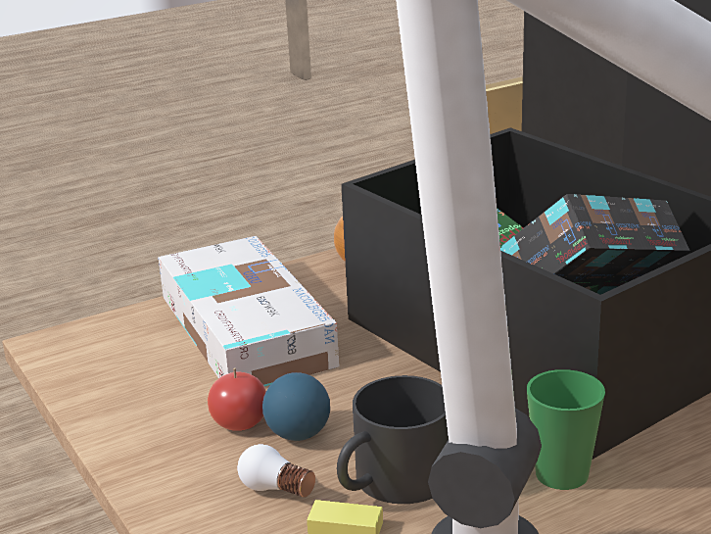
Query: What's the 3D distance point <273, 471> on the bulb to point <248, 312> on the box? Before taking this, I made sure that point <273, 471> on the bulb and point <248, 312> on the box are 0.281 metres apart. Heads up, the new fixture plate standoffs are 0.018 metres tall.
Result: 0.281 metres
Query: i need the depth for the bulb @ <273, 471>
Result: 1.168 metres
